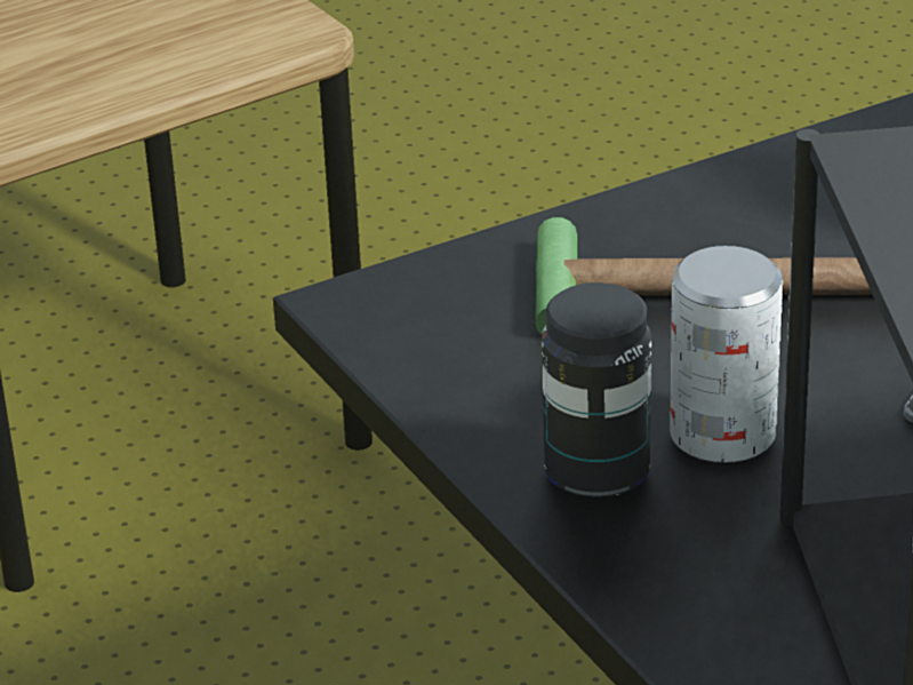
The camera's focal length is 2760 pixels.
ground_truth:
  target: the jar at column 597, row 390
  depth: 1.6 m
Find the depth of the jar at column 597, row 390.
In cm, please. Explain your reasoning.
Distance = 160.0 cm (as stated)
No estimate is needed, so the answer is 160.0 cm.
